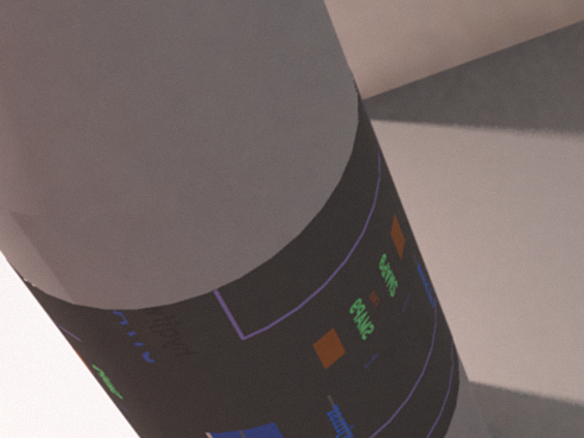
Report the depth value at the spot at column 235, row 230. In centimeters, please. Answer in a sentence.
The camera is separated from the spot at column 235, row 230 by 21.1 centimetres.
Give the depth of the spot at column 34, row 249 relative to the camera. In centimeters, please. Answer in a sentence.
The camera is separated from the spot at column 34, row 249 by 21.3 centimetres.
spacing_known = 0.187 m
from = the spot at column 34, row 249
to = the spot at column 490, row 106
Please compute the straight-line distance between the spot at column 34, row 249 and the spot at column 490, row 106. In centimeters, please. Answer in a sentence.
Between the spot at column 34, row 249 and the spot at column 490, row 106, the distance is 18.7 centimetres.
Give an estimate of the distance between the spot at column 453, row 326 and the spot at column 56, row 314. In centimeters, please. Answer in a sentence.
The Euclidean distance from the spot at column 453, row 326 to the spot at column 56, row 314 measures 13.1 centimetres.
